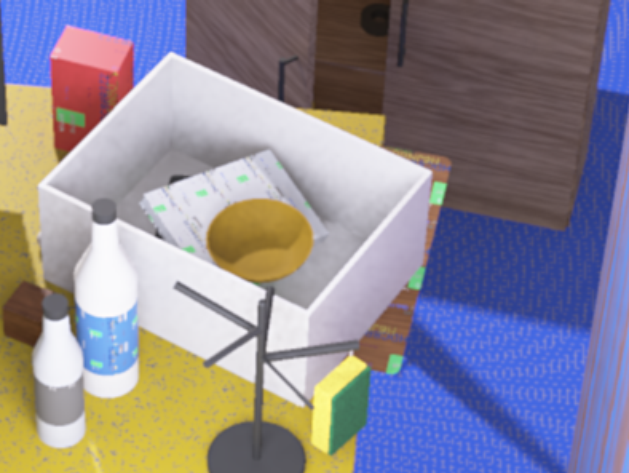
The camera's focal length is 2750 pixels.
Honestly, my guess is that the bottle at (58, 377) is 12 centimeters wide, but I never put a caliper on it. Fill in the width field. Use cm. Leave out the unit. 6
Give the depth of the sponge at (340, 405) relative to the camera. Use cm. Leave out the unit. 326
